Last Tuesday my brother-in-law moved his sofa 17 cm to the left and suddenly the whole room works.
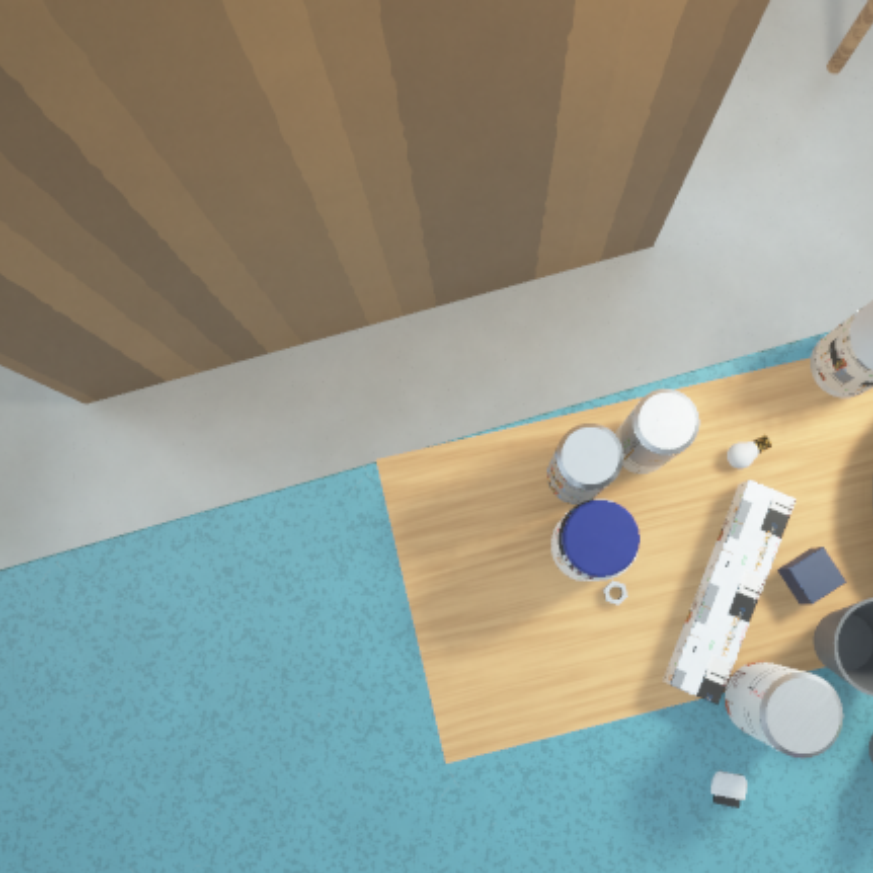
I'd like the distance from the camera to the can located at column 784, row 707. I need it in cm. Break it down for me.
Physical size ≈ 6.1 cm
Opposite edges: (766, 742), (802, 671)
Size in pixels = sqrt((802 - 766)^2 + (742 - 671)^2) = 80 px
Focal length ≈ 970 px
Depth = focal length * physical size / size in pixels = 970 * 6.1 / 80 = 74.0 cm
